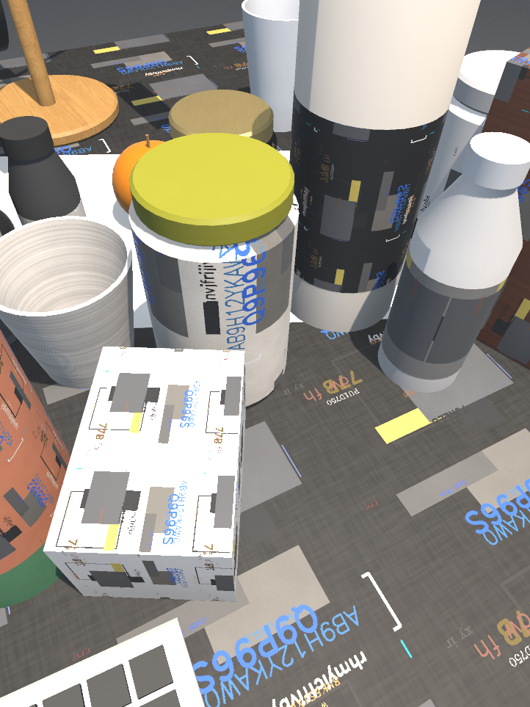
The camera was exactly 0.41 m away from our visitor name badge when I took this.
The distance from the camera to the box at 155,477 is 0.233 m.
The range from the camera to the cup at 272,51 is 0.507 m.
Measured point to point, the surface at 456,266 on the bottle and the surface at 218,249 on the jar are 0.126 m apart.
